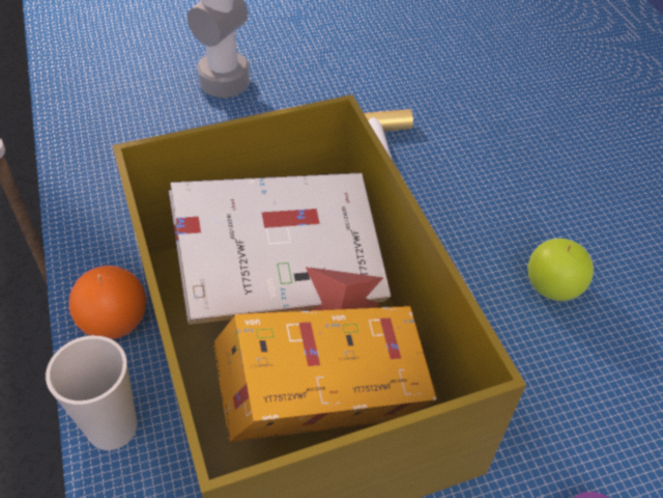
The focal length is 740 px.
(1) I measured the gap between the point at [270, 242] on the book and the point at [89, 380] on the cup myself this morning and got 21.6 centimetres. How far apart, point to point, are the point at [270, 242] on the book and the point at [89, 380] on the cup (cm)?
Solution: 21.6 cm
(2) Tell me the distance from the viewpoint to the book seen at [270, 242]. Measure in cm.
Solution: 71.2 cm
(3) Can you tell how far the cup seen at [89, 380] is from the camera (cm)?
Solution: 70.2 cm
